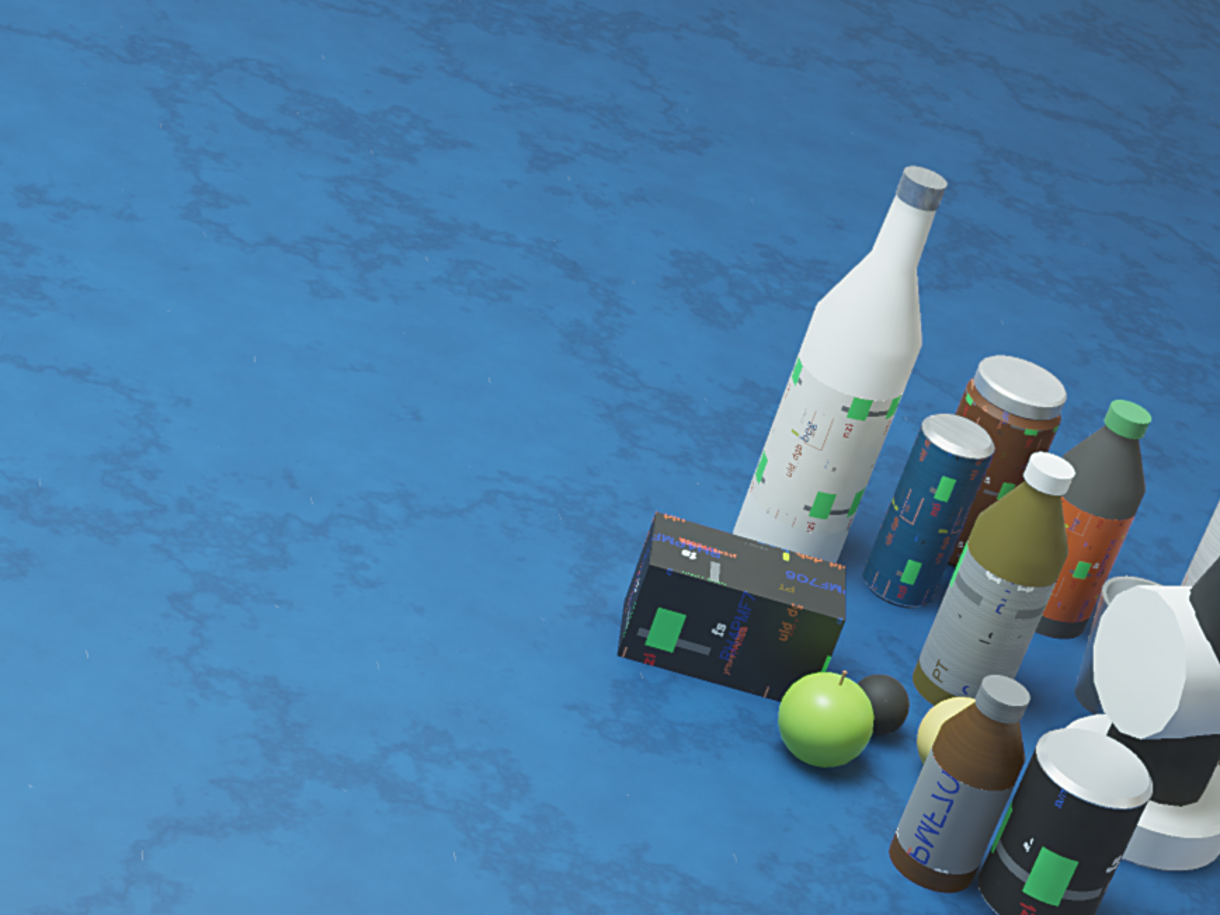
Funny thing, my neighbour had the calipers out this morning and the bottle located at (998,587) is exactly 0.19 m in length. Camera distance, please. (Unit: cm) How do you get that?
Physical size = 19.0 cm, as given
Endpoints: (953, 698), (1056, 457)
Size in the image = sqrt((1056 - 953)^2 + (698 - 457)^2) = 262 px
Focal length: about 2840 px
Distance from the camera = focal length * physical size / size in the image = 2840 * 19.0 / 262 = 206.0 cm
